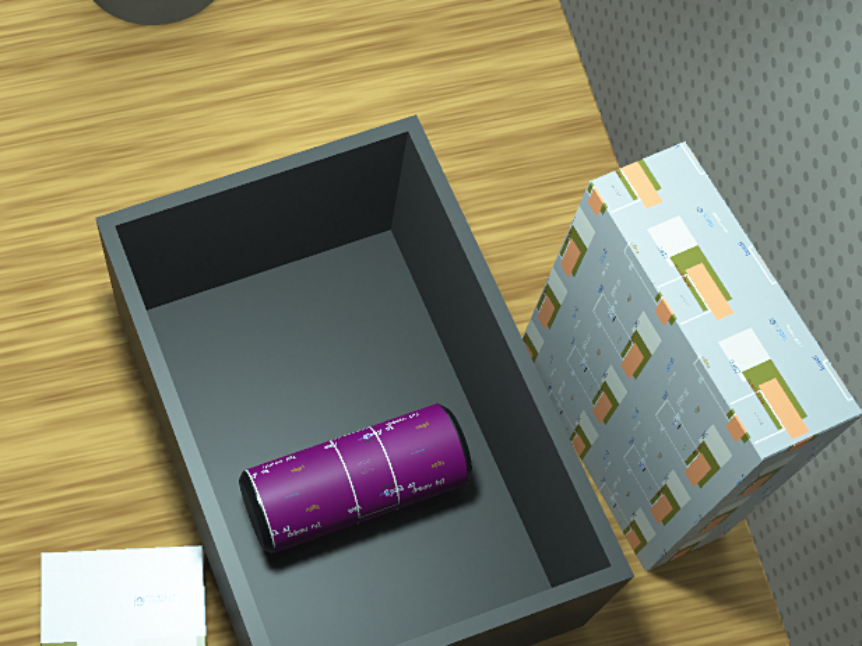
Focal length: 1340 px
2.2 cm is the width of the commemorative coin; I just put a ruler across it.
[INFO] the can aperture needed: 5.1 cm.
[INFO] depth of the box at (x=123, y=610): 79 cm.
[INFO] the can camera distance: 78.7 cm.
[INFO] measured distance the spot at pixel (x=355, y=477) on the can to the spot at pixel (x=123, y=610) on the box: 15.8 cm.
